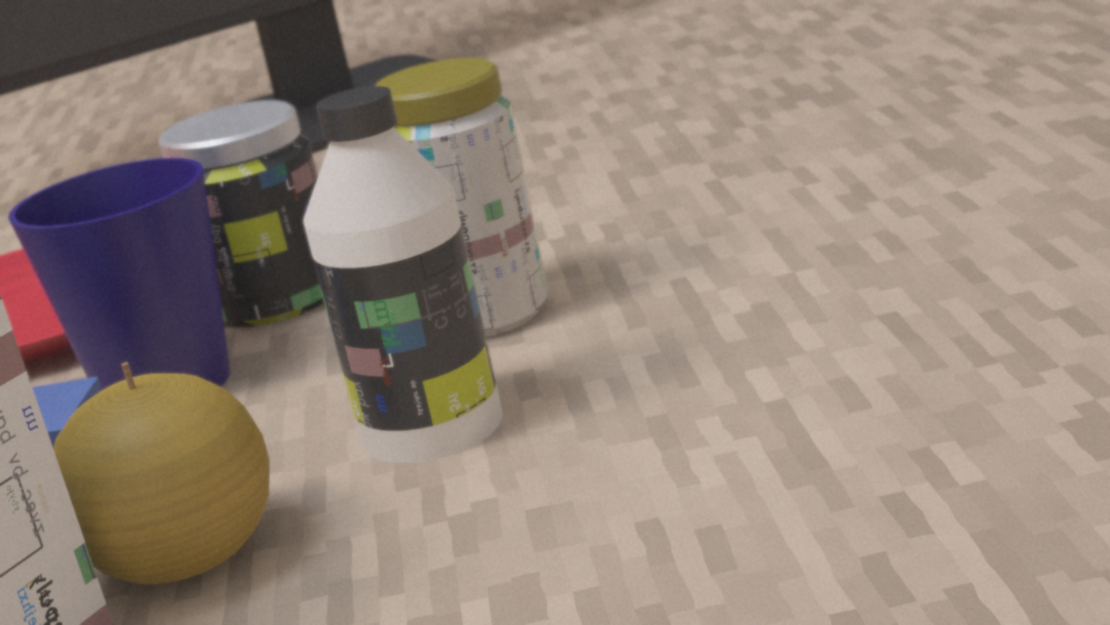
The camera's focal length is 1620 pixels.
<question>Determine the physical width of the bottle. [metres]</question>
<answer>0.061</answer>
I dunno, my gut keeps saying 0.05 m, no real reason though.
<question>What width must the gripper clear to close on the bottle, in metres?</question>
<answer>0.061</answer>
